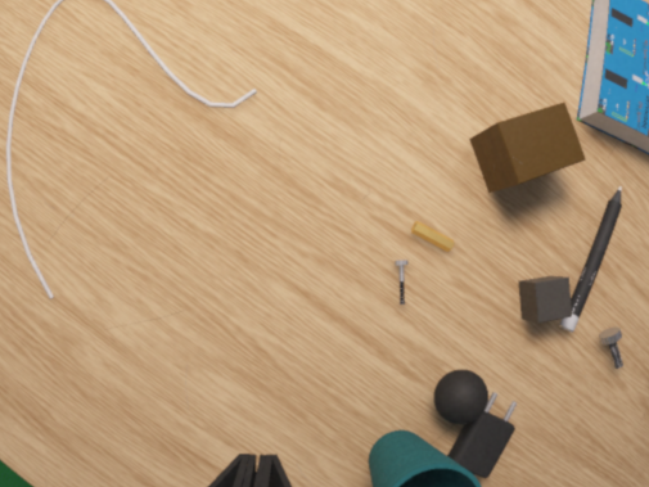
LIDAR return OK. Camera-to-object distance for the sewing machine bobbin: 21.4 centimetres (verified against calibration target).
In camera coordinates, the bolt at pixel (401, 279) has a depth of 37.9 centimetres.
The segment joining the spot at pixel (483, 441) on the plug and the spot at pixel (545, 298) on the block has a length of 11.4 centimetres.
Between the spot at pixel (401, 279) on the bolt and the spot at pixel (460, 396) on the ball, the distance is 9.2 centimetres.
